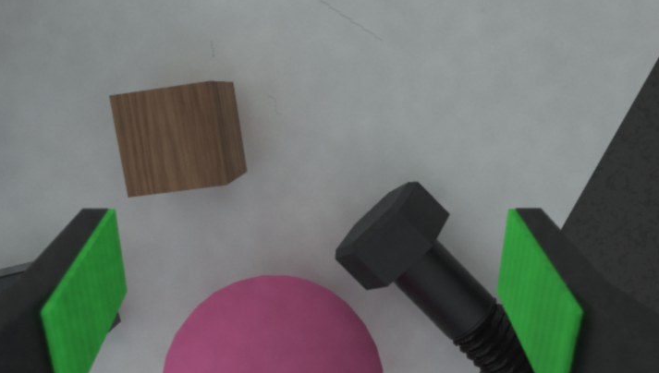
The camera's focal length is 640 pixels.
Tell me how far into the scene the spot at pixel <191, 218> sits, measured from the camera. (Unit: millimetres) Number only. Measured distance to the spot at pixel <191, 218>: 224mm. 224
